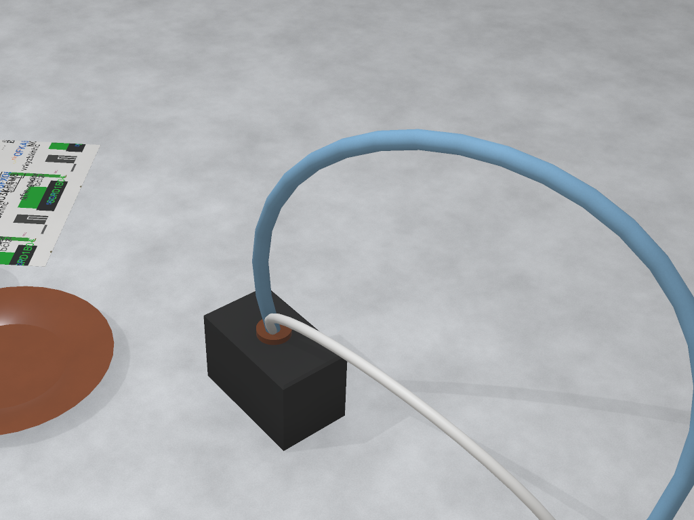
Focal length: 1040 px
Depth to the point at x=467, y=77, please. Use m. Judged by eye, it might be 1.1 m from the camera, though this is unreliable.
Close to 1.246 m.
